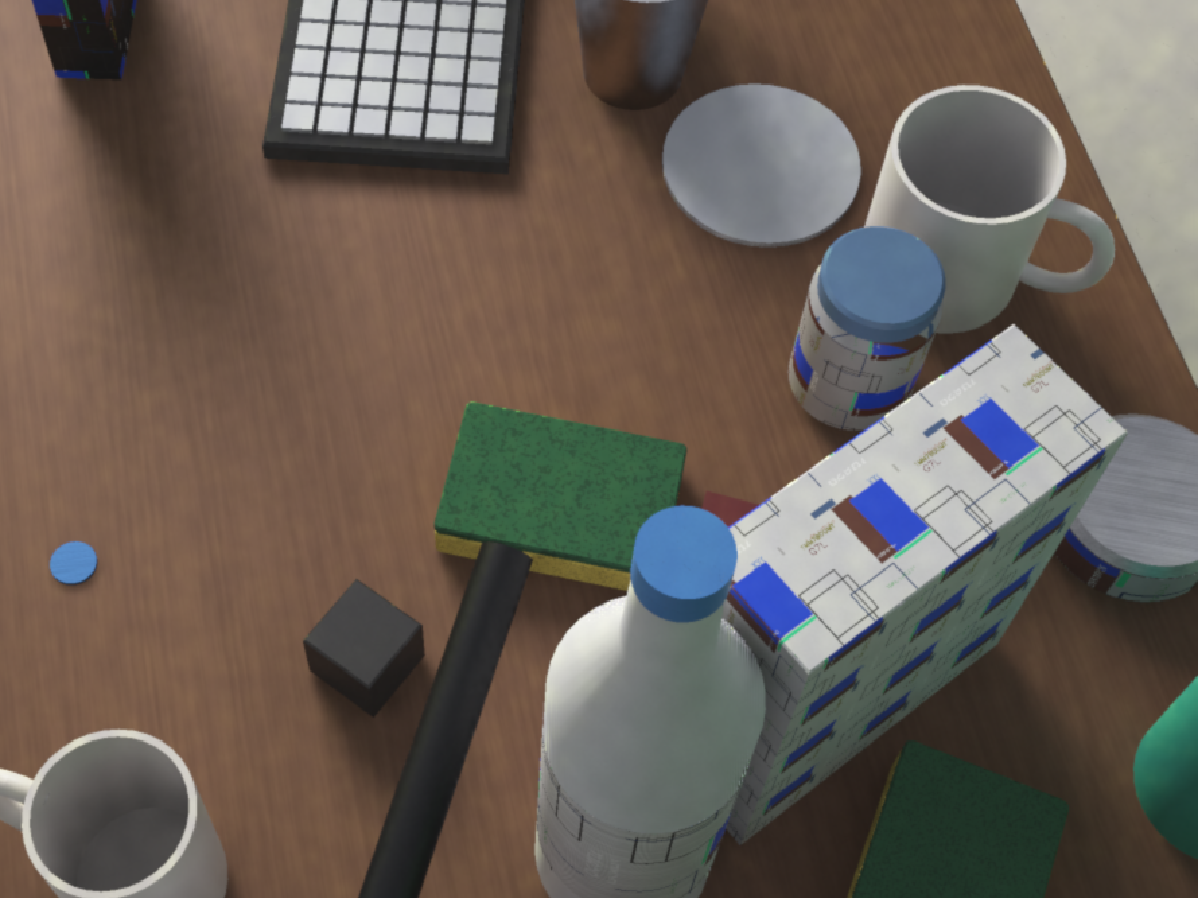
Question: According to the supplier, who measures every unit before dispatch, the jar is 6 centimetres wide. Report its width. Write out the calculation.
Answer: Actual span ≈ 6.0 cm (given)
So the width is 6.0 cm.
